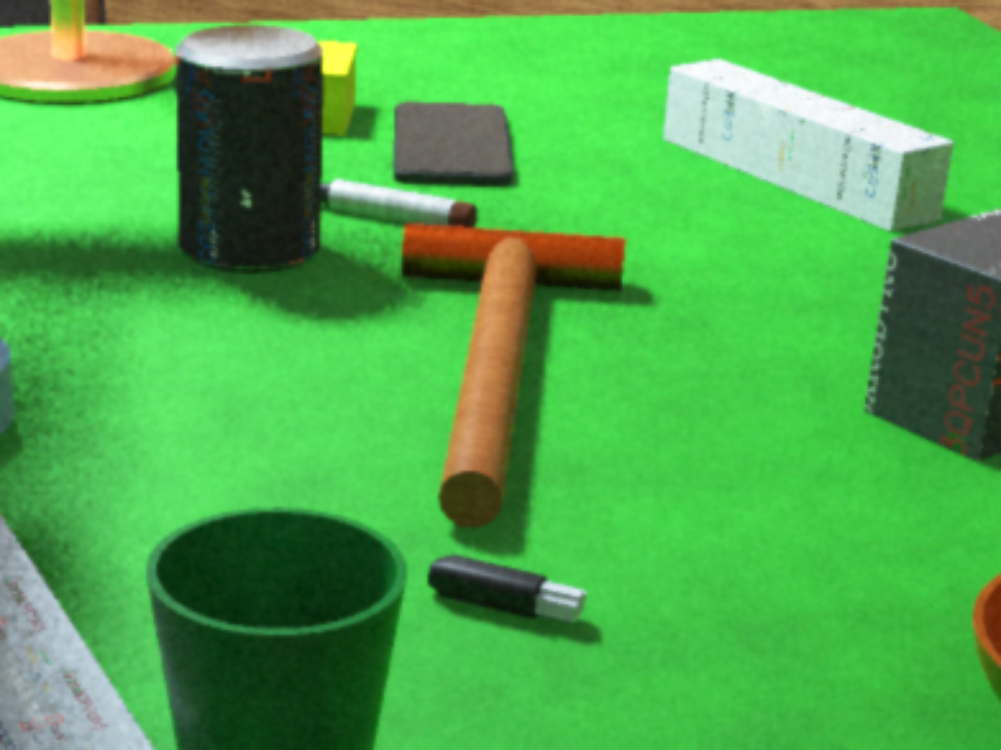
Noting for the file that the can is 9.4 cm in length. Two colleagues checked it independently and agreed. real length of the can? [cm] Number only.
9.4
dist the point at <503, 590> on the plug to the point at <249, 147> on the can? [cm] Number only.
27.4
